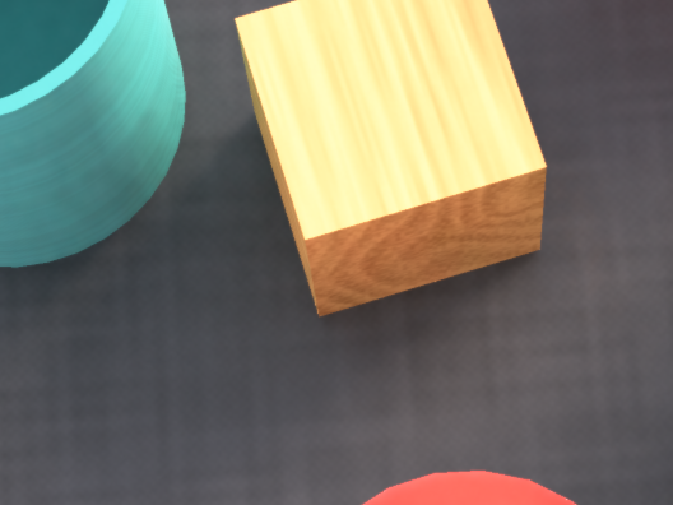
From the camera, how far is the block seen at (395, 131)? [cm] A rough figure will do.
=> about 47 cm
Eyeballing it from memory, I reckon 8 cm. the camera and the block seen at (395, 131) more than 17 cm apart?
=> yes
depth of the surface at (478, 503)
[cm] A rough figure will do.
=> about 44 cm
